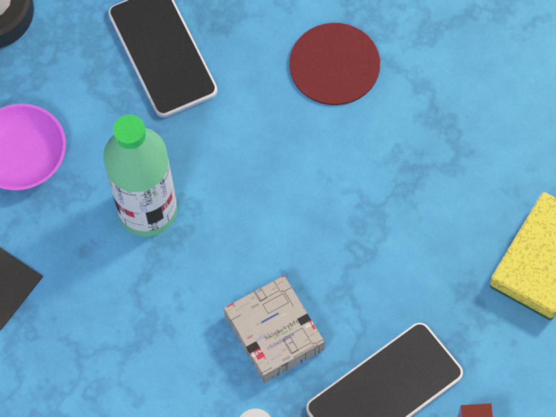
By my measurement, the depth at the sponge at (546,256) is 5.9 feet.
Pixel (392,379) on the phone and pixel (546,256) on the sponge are 0.7 feet apart.
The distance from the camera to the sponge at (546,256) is 5.9 feet.
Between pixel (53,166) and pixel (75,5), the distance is 0.7 feet.
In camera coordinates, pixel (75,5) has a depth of 6.4 feet.
